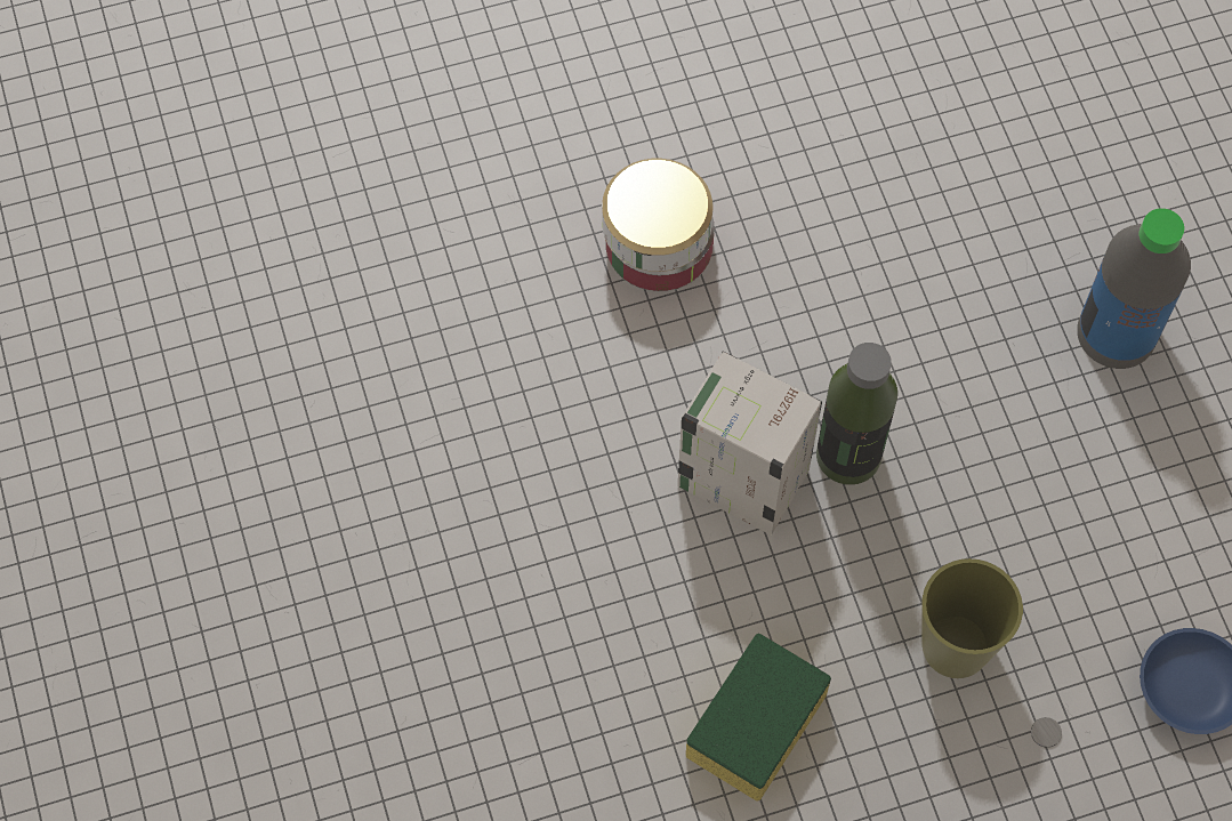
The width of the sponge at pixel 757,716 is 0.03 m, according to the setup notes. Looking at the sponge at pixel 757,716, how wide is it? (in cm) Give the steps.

Actual size ≈ 3.0 cm (your figure)
No estimate is needed, so the answer is 3.0 cm.
